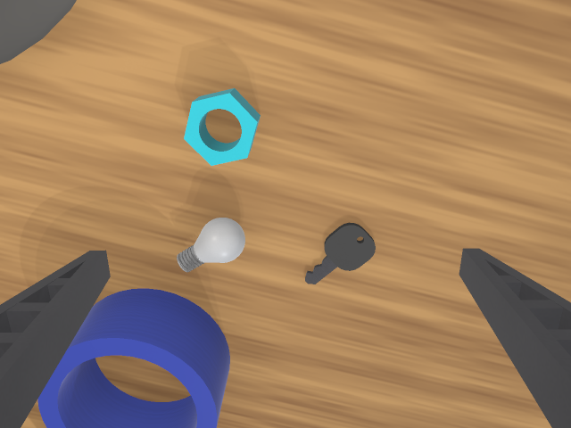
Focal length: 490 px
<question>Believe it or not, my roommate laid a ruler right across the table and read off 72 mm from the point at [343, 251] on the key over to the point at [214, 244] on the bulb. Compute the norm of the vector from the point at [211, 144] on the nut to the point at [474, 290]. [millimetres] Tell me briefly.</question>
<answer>Straight line: 152 mm.</answer>
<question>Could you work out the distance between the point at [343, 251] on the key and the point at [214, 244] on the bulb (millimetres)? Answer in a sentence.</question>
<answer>I get 72 mm.</answer>
